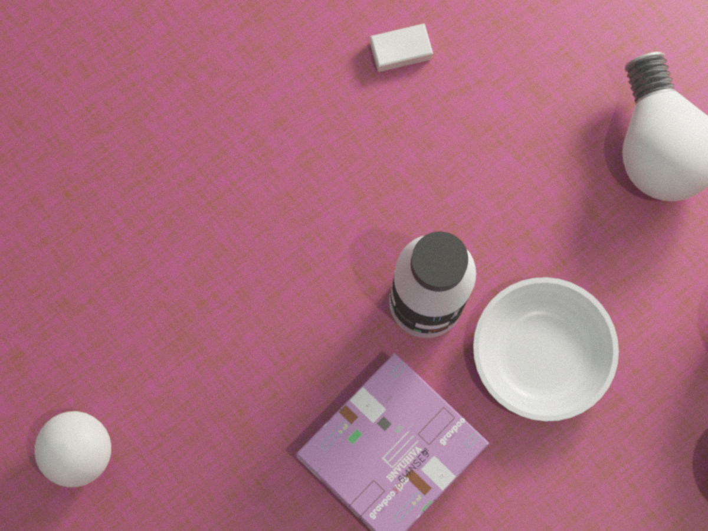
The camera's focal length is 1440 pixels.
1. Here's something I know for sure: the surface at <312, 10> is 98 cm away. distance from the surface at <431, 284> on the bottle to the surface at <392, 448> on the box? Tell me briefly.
Straight line: 12.8 cm.
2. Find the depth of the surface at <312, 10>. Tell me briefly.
It's 98 cm.
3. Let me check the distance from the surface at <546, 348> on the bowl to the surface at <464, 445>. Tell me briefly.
I get 8.8 cm.
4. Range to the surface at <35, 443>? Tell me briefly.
That's 91.2 cm.
